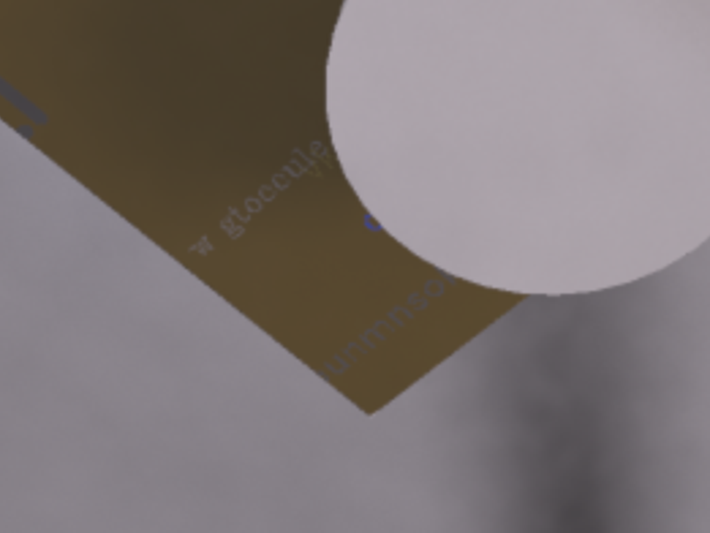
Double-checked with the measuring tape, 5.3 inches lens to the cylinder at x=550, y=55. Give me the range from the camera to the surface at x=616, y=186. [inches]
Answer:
5.6
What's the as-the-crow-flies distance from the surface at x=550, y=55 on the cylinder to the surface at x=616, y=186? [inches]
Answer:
0.7
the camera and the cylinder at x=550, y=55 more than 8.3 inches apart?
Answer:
no
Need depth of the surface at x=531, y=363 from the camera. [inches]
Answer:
11.2
